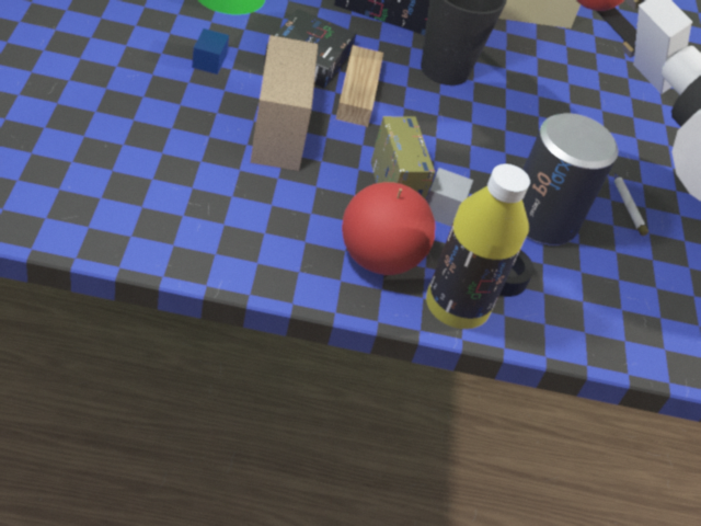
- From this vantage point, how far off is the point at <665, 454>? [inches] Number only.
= 66.9
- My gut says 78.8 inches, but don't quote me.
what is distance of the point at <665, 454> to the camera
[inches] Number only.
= 66.9
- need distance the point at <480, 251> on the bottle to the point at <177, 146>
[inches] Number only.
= 13
